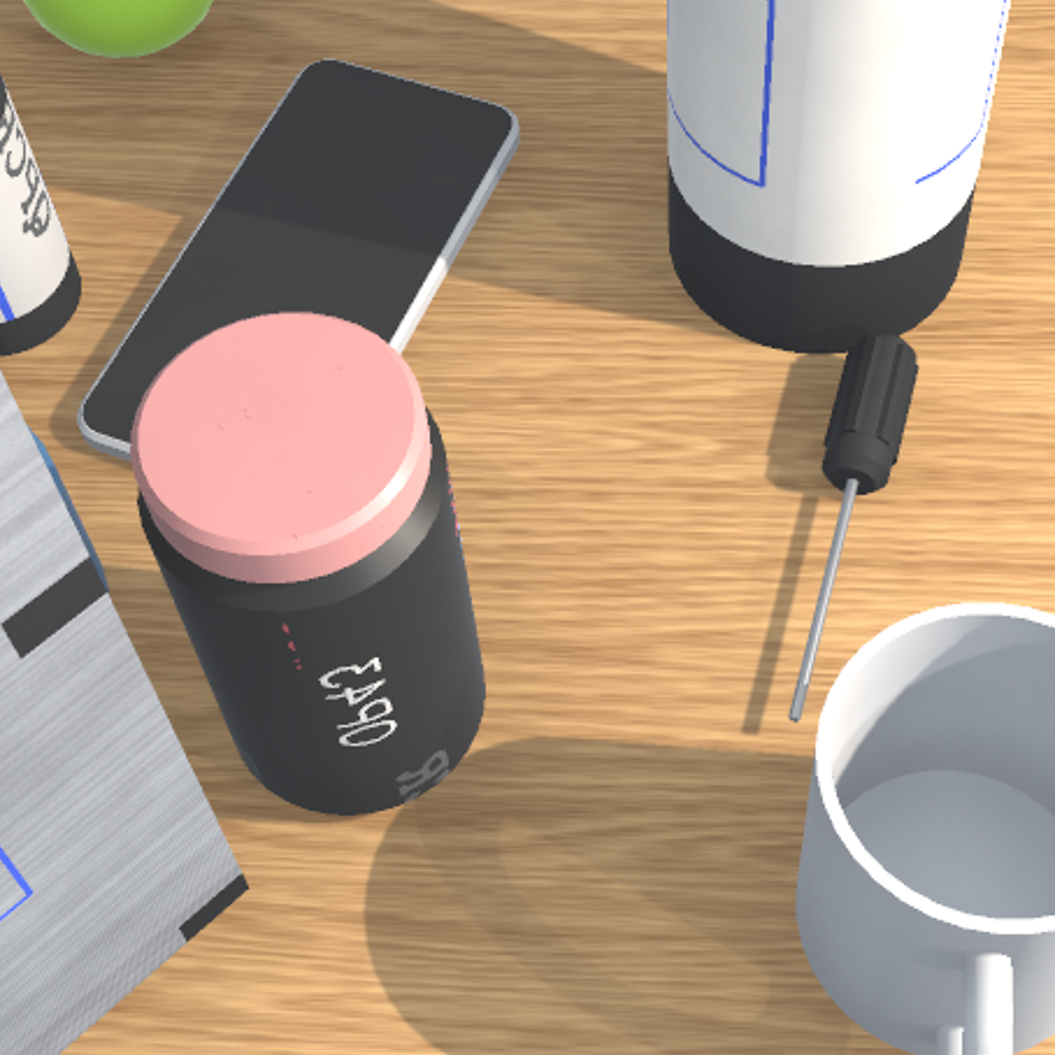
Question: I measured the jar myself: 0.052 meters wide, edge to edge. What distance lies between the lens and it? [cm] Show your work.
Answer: Physical size ~ 5.2 cm (from the question)
Endpoints: (181, 620), (453, 505)
Apparent size = sqrt((453 - 181)**2 + (620 - 505)**2) = 295 px
Focal length ~ 1990 px
Depth = focal length * physical size / apparent size = 1990 * 5.2 / 295 = 35.1 cm
